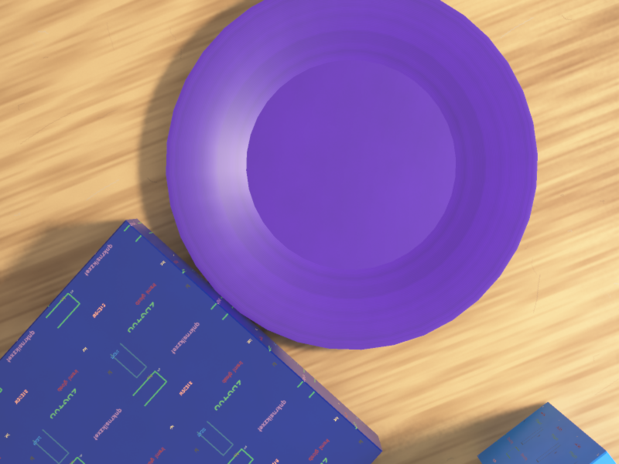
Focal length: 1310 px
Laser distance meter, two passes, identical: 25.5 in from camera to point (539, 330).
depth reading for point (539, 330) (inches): 25.5
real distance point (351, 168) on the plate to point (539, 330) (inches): 4.8
